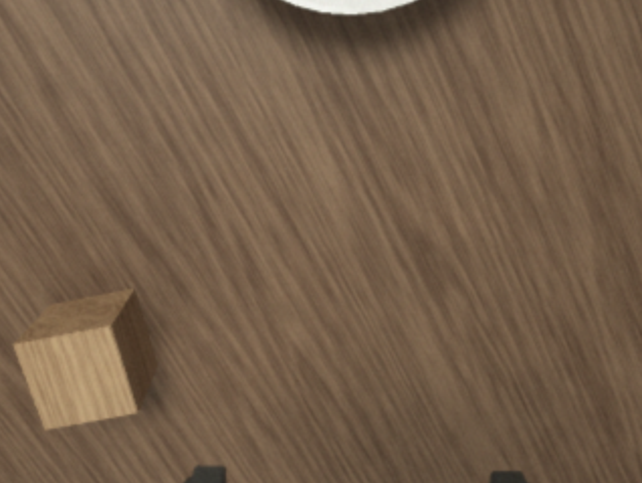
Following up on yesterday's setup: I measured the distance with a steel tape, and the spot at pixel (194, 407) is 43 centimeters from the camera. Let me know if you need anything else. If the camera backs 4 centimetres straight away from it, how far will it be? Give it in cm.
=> 47 centimetres
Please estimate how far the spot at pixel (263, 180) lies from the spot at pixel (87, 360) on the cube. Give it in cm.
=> Approx. 15.5 centimetres
